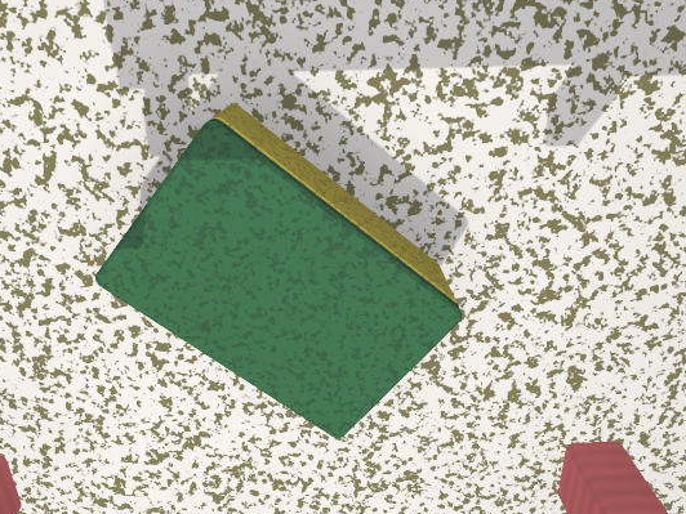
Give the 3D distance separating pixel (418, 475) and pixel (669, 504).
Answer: 0.11 m
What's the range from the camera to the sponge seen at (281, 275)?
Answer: 0.16 m
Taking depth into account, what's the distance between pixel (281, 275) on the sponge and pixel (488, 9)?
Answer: 0.1 m
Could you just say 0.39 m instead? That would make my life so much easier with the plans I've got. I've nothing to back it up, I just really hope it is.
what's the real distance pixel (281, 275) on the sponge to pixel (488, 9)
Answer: 0.1 m
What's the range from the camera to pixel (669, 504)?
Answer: 0.24 m
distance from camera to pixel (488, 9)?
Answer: 0.17 m
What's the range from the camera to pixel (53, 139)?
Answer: 0.18 m
